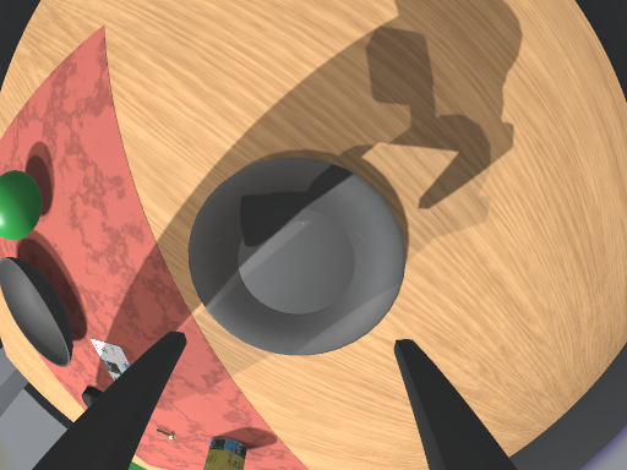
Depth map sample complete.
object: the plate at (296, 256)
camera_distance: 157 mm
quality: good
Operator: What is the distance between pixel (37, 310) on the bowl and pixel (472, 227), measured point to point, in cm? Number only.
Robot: 45.8
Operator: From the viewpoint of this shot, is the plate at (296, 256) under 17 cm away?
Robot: Yep.
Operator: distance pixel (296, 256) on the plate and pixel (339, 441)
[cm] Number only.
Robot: 25.2
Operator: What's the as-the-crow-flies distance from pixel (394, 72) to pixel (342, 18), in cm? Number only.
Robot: 4.6
